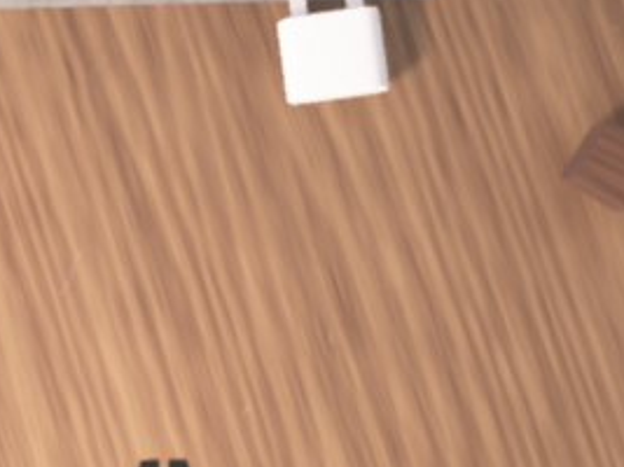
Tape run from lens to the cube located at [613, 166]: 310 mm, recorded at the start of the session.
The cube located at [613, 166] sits 310 mm from the camera.
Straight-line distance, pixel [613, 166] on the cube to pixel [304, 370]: 113 mm.
